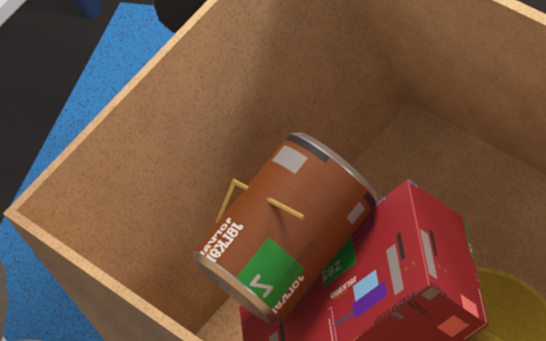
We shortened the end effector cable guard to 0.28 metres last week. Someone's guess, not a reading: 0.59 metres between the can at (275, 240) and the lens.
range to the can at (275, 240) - 1.49 metres
